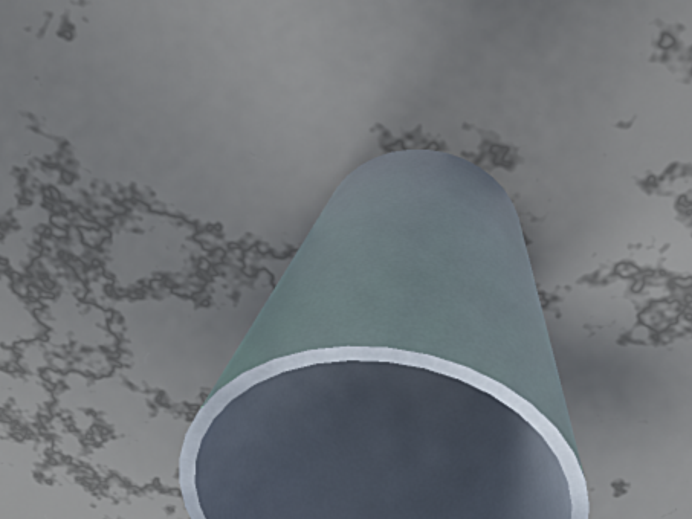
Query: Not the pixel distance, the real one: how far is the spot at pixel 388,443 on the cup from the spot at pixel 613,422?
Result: 85 mm
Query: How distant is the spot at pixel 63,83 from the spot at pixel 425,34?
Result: 94 mm
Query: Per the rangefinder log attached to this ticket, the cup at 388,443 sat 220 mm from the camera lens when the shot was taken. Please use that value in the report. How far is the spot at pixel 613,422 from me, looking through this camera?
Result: 268 mm
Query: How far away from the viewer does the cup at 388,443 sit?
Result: 220 mm
